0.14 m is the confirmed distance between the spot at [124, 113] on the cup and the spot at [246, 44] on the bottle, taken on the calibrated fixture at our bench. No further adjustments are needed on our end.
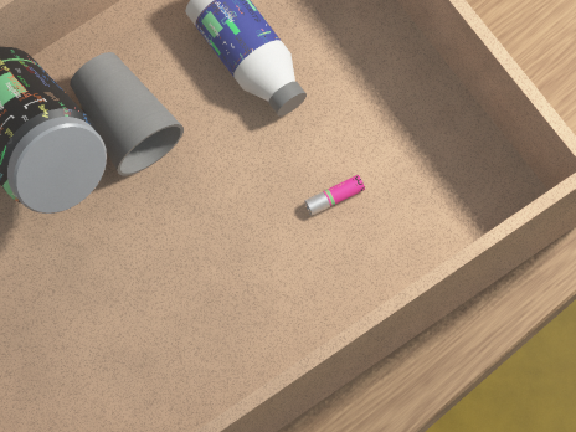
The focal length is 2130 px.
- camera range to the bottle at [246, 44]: 2.07 m
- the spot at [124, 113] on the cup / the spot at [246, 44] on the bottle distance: 0.14 m
